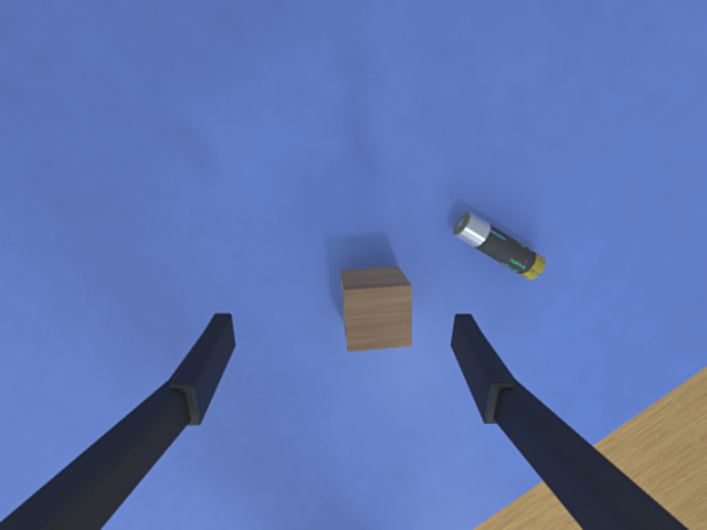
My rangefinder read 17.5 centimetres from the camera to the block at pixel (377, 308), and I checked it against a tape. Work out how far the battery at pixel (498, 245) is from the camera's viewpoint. 19 centimetres
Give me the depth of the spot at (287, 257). 19.7 centimetres
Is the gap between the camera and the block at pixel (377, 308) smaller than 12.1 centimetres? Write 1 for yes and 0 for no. 0
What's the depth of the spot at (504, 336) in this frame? 22.1 centimetres
